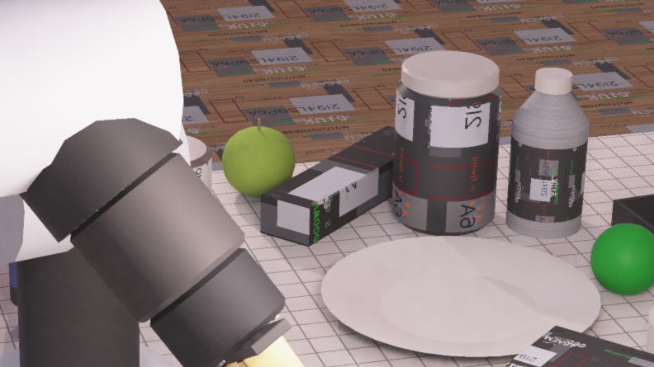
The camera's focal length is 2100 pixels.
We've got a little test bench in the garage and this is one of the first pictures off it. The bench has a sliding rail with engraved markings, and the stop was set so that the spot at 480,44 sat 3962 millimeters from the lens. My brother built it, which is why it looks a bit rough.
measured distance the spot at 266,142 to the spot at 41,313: 377 millimeters
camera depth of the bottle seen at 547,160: 1417 millimeters
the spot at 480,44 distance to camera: 3962 millimeters
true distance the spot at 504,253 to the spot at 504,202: 113 millimeters
